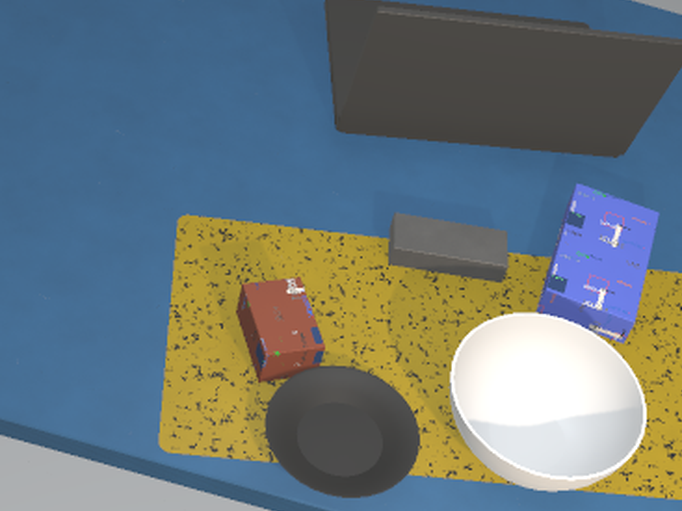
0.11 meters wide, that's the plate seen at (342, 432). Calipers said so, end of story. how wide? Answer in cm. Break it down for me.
True size = 11.0 cm (your figure)
There's nothing to calculate: the width is 11.0 cm.
